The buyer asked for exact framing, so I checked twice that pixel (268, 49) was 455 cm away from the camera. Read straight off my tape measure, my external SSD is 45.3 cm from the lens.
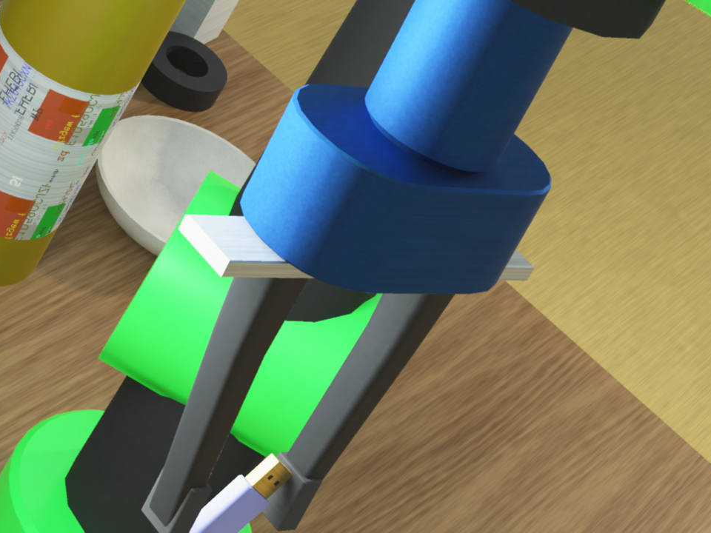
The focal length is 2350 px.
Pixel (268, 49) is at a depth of 455 cm.
